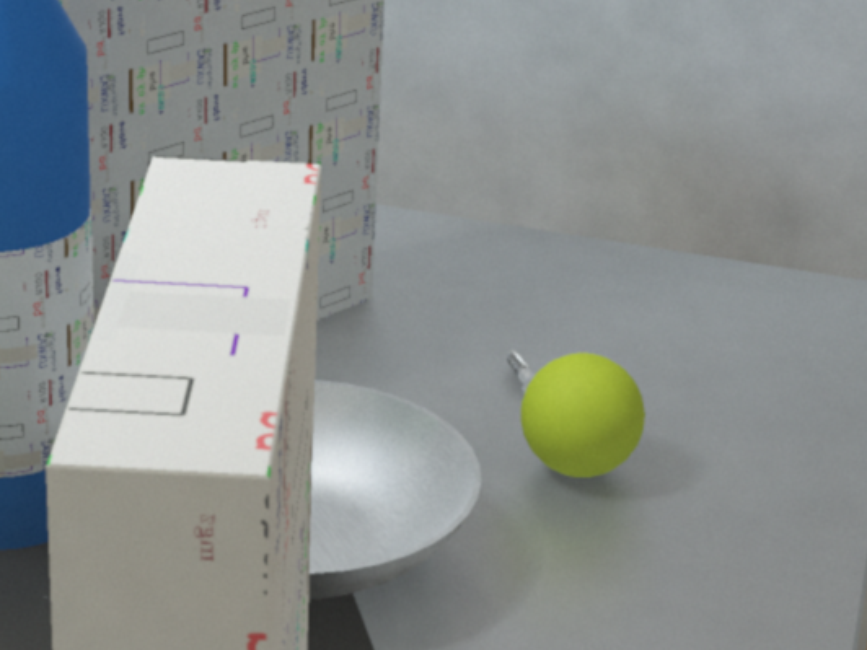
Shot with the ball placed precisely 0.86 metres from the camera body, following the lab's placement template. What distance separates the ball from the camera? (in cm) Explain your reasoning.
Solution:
Depth ≈ 86.0 cm, as given
So the depth is 86.0 cm.
